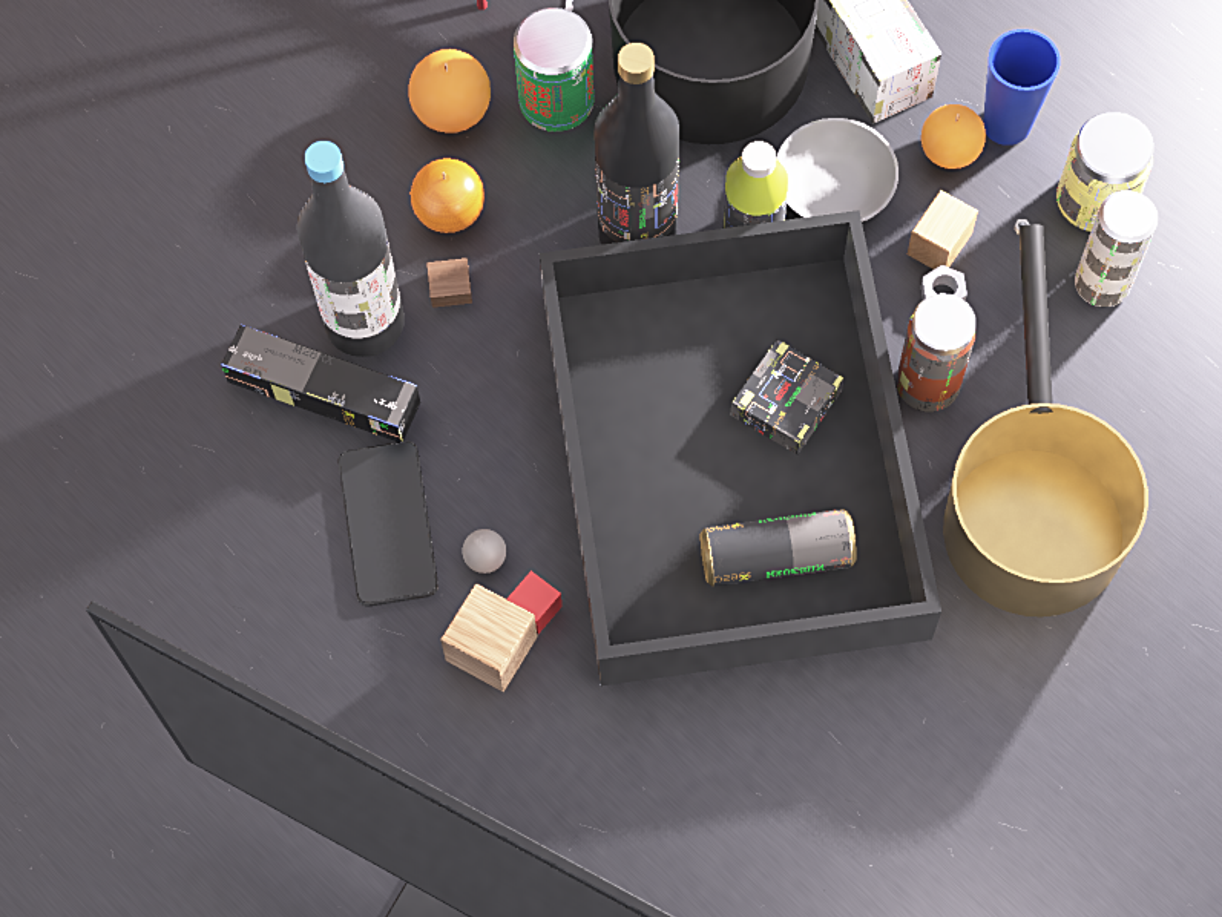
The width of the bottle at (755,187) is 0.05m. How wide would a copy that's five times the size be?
That would be 0.25m.
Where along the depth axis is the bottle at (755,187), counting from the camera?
The depth is 1.89m.
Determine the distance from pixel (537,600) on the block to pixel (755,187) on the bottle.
0.38m
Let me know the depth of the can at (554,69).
1.94m from the camera.
